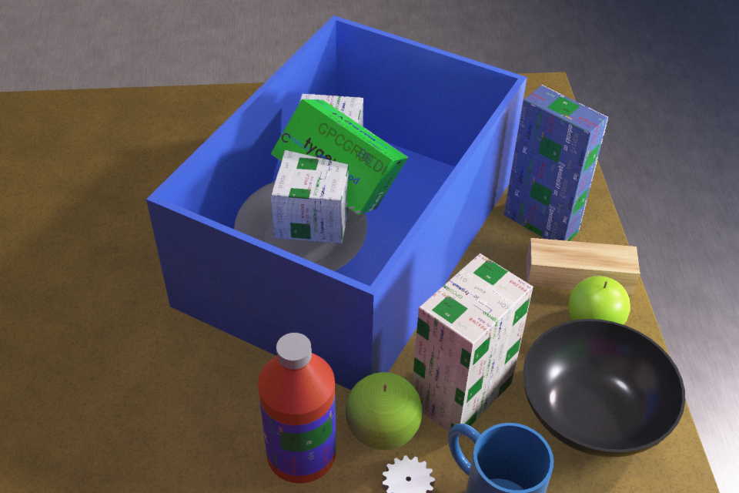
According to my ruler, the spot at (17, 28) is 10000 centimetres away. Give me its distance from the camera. That 10000 centimetres doesn't fit this picture. I'd estimate 251.6 centimetres.
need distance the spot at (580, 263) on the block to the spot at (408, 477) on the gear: 32.9 centimetres
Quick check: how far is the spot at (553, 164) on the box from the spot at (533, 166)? 3.1 centimetres
